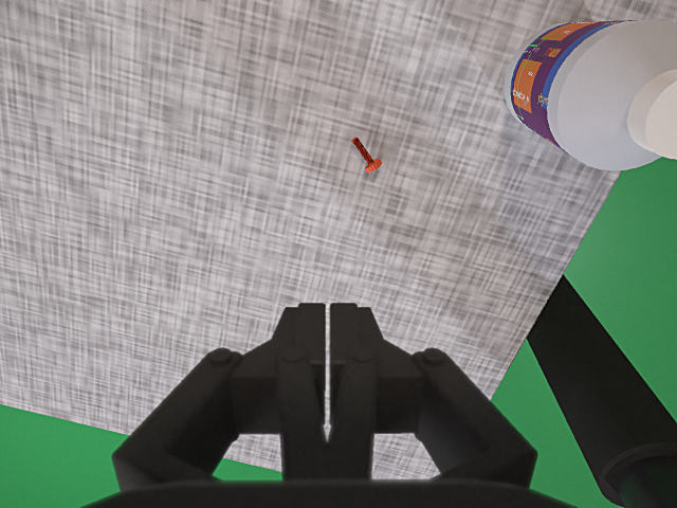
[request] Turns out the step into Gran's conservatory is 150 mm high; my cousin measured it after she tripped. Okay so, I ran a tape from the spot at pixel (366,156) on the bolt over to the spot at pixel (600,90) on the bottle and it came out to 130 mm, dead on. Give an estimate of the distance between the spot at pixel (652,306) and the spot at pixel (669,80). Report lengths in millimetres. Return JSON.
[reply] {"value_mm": 1278}
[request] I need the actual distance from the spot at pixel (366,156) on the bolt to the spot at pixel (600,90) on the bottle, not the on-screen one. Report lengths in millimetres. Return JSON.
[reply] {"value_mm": 130}
